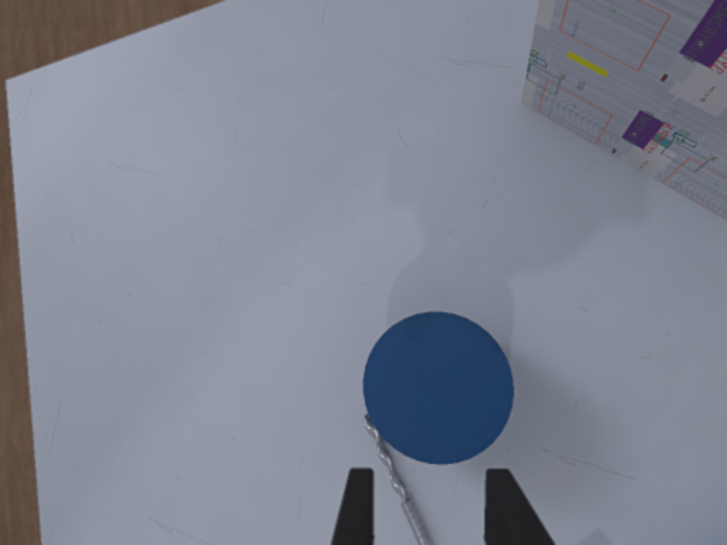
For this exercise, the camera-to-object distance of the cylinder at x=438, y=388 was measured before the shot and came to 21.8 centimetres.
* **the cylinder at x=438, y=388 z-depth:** 21.8 centimetres
